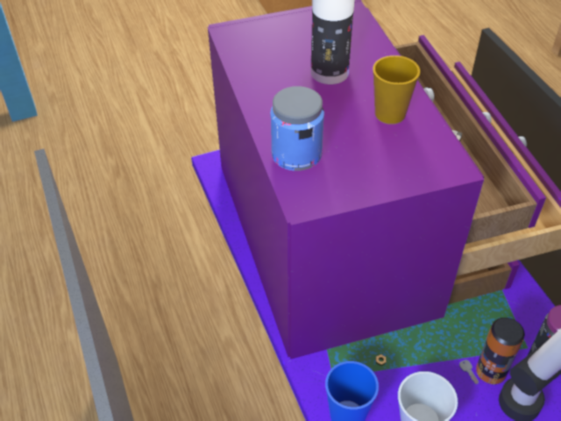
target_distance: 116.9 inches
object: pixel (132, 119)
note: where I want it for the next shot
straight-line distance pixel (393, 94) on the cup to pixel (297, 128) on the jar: 6.9 inches
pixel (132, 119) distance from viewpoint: 108.9 inches
